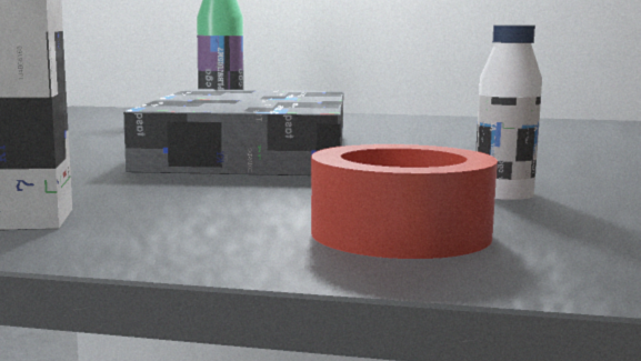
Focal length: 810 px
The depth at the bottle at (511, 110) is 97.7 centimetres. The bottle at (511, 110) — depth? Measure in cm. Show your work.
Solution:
Distance ≈ 97.7 cm (as stated)
Answer: 97.7 cm
